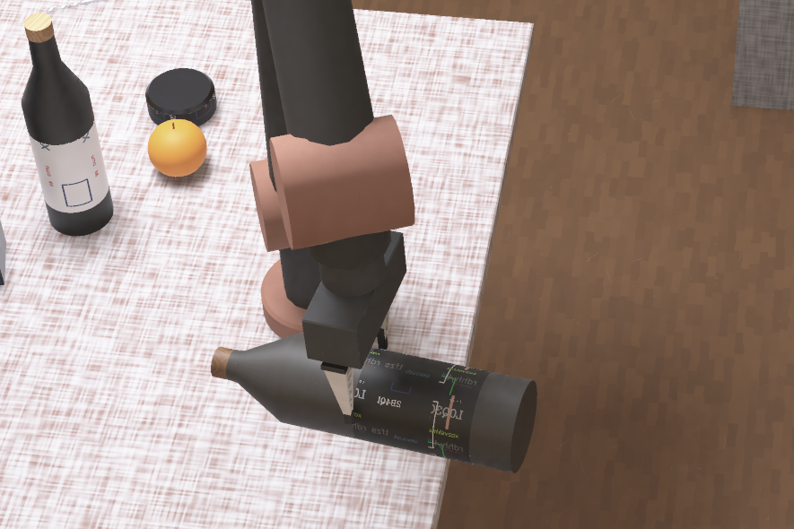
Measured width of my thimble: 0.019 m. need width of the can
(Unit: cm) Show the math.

Distance ≈ 257.9 cm
Edge pixels: (145, 97), (215, 97)
Apparent size = 215 − 145 = 70 px
Focal length ≈ 2090 px
Real size = distance × apparent size / focal length = 257.9 × 70 / 2090 = 8.6 cm
